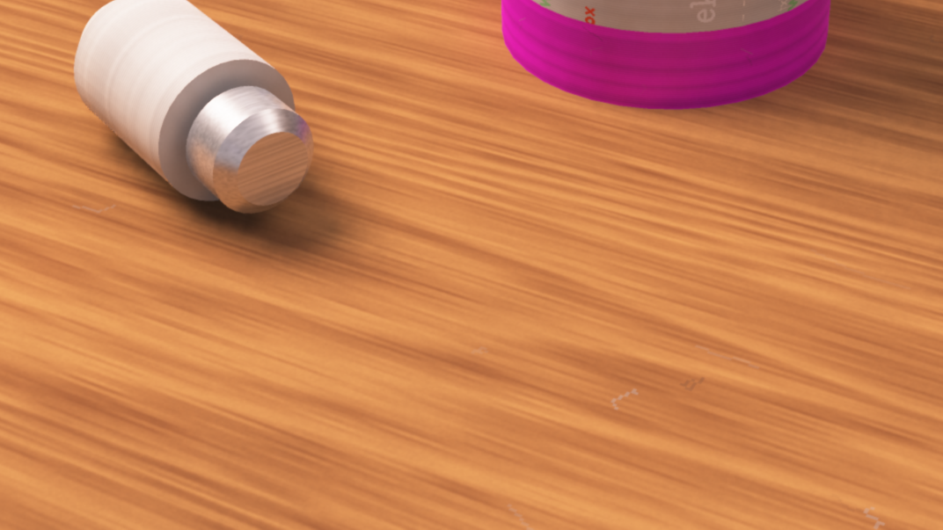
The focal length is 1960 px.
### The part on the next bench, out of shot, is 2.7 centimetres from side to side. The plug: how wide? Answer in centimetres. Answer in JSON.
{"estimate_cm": 2.4}

